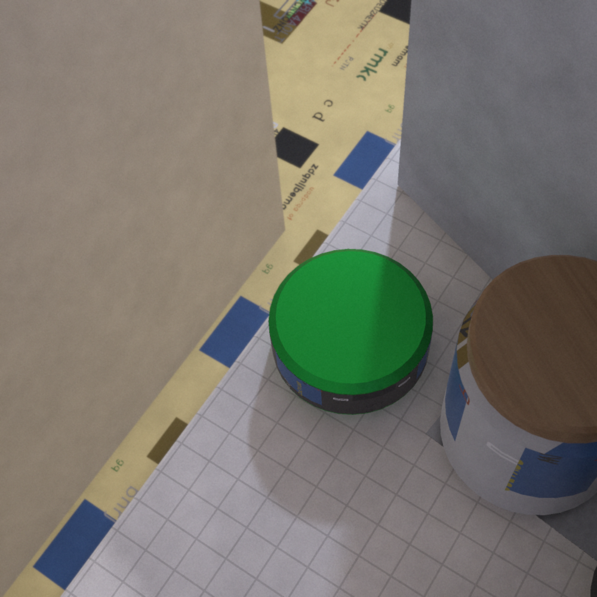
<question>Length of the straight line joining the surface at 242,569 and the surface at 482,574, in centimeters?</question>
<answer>11.5 cm</answer>
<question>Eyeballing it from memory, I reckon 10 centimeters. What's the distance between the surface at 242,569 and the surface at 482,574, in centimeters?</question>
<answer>11.5 cm</answer>
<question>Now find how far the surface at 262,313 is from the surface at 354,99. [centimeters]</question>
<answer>39.8 cm</answer>
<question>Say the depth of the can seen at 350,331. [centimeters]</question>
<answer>46.1 cm</answer>
